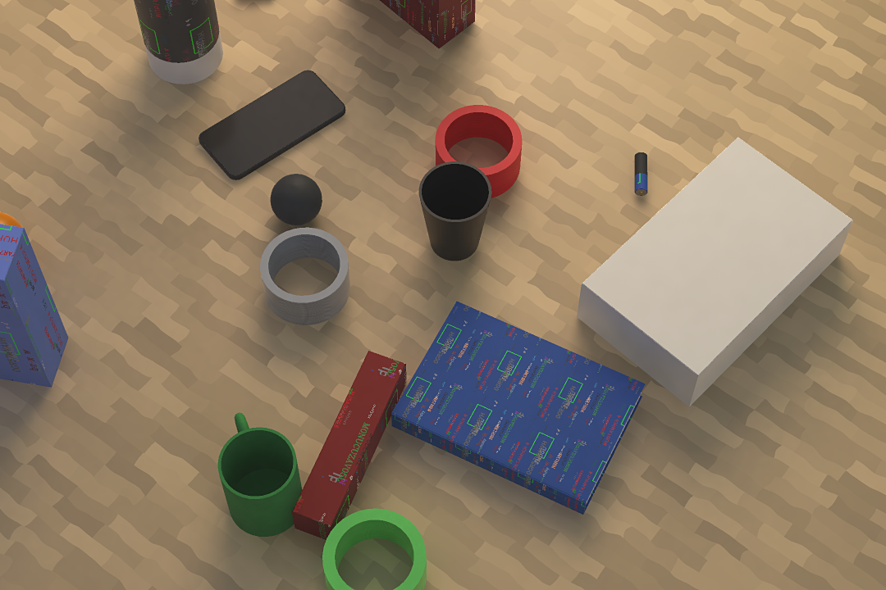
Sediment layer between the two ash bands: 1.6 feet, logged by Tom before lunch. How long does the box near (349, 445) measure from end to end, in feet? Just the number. 0.7
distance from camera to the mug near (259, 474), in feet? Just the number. 5.5
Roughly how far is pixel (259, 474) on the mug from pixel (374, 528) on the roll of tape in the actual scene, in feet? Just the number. 0.5
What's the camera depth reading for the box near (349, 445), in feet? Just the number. 5.4
